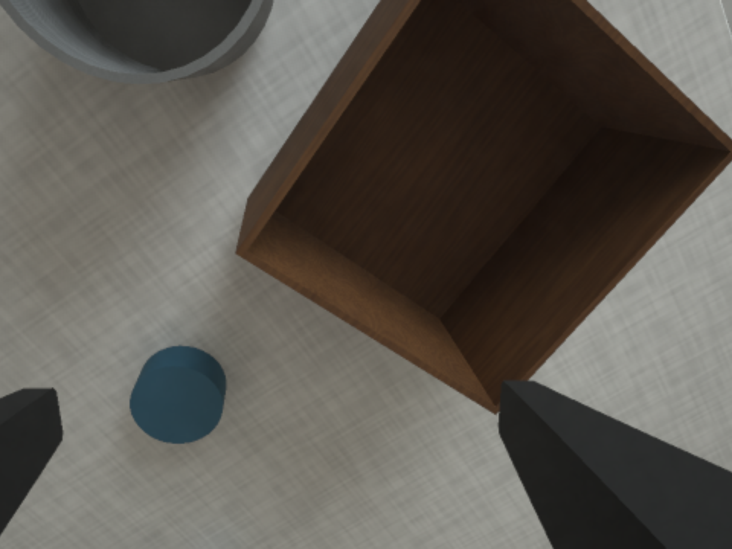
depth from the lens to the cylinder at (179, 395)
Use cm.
Around 27.1 centimetres.
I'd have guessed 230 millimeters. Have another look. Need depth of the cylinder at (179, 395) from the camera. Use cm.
Around 27.1 centimetres.
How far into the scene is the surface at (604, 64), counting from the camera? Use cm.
Around 20.1 centimetres.
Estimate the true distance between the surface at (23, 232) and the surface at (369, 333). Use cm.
Around 17.9 centimetres.
